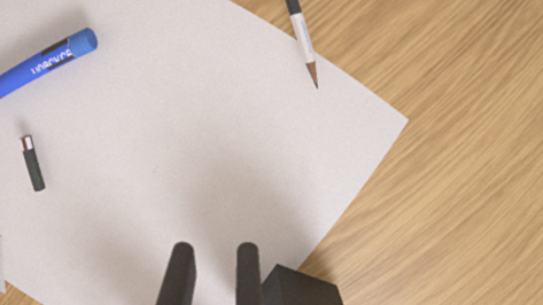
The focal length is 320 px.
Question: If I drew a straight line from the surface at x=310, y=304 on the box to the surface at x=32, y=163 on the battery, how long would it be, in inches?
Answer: 9.2 inches

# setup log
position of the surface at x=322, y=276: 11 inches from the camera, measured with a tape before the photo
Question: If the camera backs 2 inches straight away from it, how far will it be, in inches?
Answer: 13 inches

